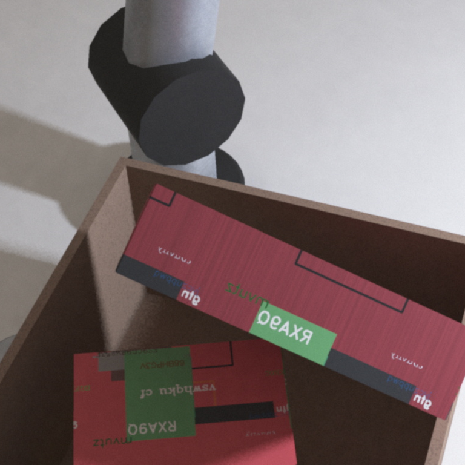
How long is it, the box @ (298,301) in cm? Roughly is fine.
21
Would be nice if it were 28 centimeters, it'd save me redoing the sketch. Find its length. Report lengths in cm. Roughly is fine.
21
